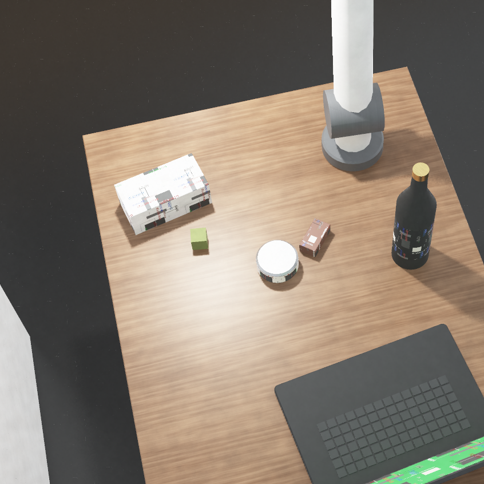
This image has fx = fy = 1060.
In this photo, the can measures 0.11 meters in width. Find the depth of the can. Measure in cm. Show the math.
Real size ~ 11.0 cm (given)
Endpoints: (256, 261), (298, 261)
Size in the image = 298 - 256 = 42 px
Distance from the camera = focal length * real size / size in the image = 1060 * 11.0 / 42 = 277.6 cm
